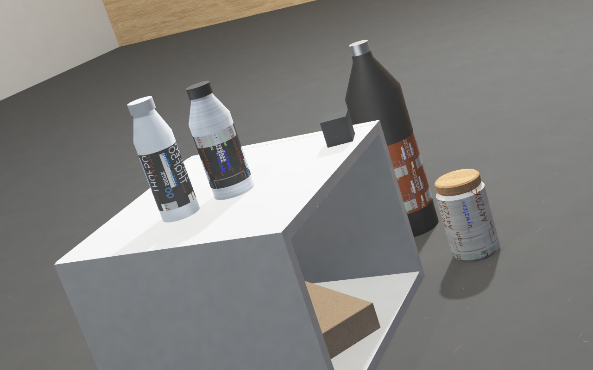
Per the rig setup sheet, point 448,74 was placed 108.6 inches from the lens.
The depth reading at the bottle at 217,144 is 49.8 inches.
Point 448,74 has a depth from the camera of 108.6 inches.
